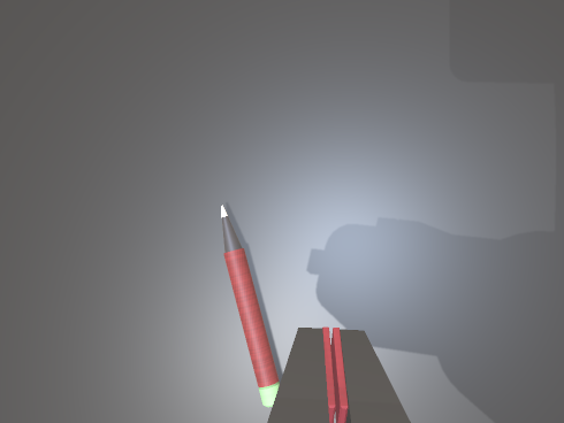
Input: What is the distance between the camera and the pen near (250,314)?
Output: Around 209 mm.
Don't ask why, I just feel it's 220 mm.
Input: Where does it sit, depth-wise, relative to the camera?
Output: The pen near (250,314) sits about 209 mm away.
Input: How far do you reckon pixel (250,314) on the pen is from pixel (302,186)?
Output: 63 mm
